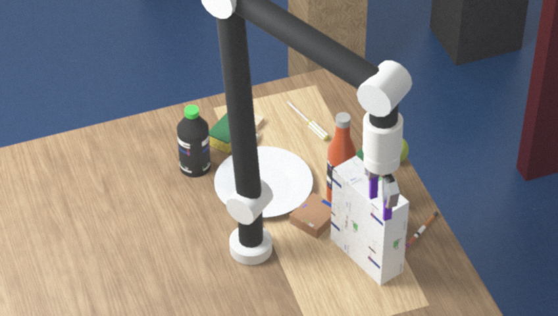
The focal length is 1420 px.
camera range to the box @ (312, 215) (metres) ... 2.98
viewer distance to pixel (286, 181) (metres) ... 3.09
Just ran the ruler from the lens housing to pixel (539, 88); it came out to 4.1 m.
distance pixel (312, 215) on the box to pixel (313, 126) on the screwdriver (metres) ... 0.29
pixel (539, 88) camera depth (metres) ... 4.1
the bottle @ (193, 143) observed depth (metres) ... 3.03
